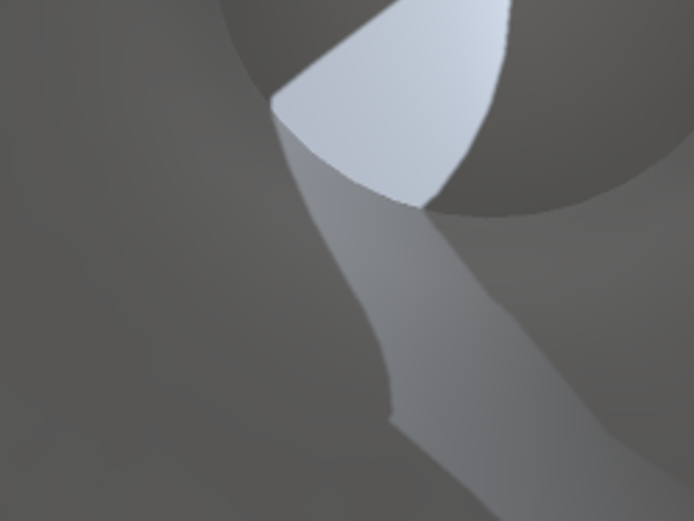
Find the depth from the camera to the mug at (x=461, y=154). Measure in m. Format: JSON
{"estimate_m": 0.119}
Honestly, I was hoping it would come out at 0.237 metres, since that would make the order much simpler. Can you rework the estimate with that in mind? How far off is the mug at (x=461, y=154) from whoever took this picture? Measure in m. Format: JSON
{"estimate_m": 0.119}
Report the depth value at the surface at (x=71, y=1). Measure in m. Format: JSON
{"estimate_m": 0.076}
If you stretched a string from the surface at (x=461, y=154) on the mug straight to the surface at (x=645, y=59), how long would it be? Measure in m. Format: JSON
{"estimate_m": 0.031}
